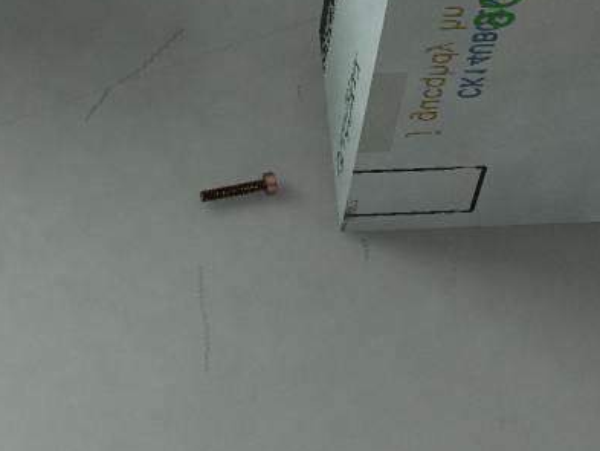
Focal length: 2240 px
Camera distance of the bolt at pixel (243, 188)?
21.6 inches.

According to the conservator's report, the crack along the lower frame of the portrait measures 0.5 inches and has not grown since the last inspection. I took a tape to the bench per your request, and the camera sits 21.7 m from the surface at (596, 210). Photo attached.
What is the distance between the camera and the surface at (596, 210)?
21.7 m can't be right. It looks like about 21.7 inches.

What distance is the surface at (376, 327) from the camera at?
The depth is 21.2 inches.

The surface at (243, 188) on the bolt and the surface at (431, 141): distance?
Just about 2.3 inches.

